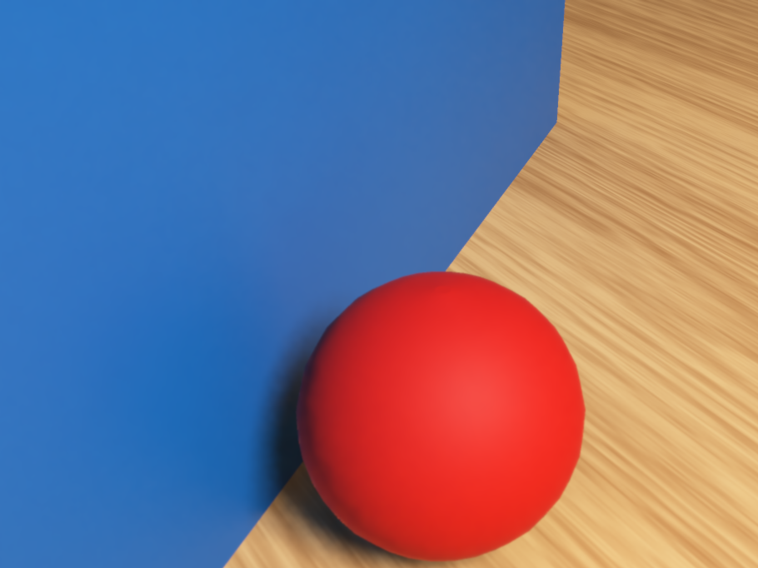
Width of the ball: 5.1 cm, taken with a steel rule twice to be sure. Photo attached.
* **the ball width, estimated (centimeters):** 5.1
